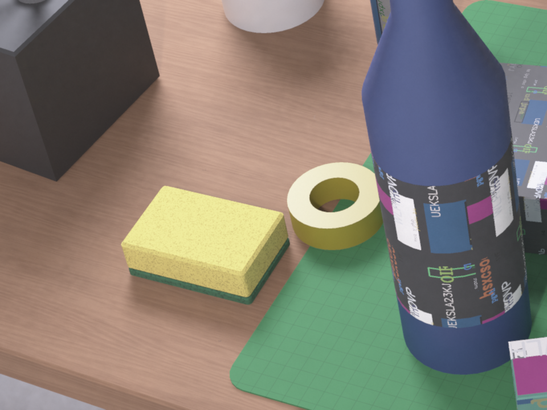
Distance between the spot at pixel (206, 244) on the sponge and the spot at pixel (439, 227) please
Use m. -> Roughly 0.202 m.
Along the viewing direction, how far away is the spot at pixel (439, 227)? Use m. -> Roughly 1.006 m.
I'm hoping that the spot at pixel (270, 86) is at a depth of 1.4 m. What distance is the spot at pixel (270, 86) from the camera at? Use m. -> Roughly 1.307 m.
